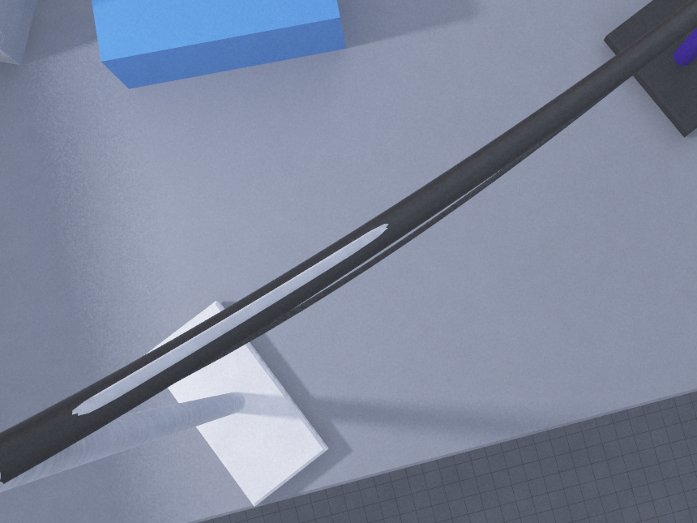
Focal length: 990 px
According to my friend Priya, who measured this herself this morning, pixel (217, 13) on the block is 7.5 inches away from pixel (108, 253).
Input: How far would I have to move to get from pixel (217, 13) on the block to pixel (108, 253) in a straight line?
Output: 7.5 inches
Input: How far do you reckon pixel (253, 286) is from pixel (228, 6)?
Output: 7.7 inches
